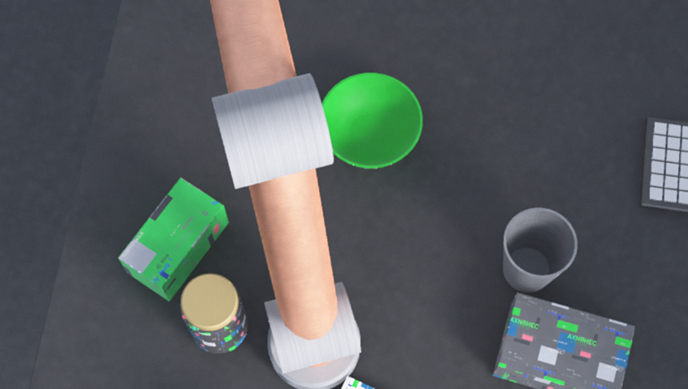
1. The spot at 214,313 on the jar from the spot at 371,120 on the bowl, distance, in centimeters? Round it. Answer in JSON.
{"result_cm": 38}
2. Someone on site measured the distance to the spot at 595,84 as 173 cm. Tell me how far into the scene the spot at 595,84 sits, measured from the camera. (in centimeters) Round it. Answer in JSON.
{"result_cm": 173}
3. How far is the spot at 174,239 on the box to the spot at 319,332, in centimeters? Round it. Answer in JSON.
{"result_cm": 26}
